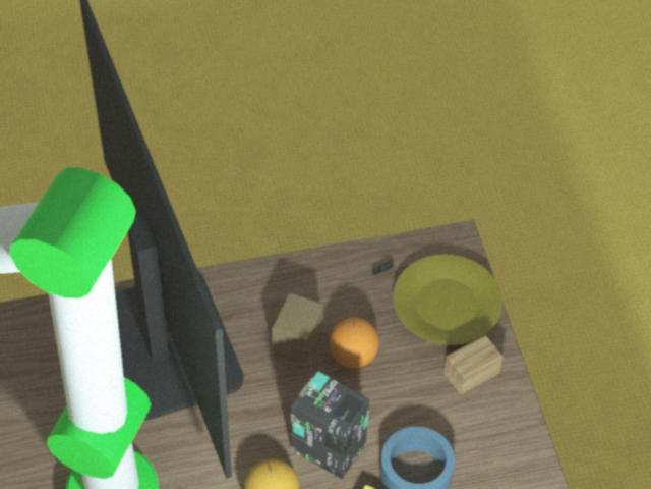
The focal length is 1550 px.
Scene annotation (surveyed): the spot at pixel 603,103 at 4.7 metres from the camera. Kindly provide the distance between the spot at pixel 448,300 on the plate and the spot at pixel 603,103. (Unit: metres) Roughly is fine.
1.8

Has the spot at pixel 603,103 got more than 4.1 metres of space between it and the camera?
Yes

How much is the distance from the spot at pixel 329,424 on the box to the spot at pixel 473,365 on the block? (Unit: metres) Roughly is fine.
0.4

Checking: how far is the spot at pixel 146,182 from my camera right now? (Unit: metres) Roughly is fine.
2.6

